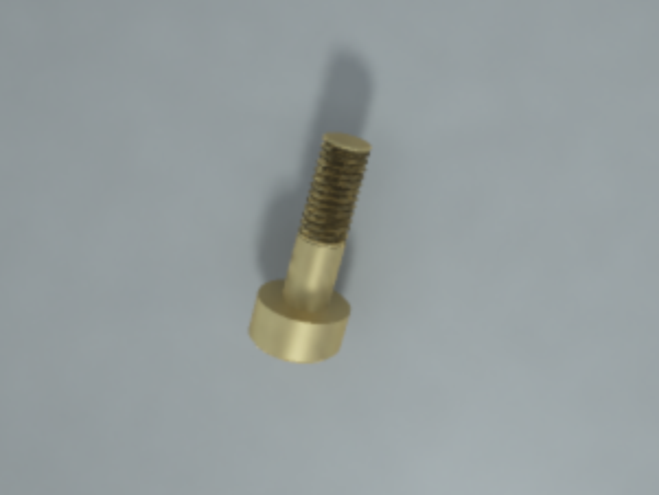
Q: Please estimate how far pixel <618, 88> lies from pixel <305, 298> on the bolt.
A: 12.1 cm
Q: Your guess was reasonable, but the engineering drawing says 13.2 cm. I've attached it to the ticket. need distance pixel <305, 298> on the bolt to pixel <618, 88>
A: 13.2 cm
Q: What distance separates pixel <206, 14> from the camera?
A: 28.4 cm
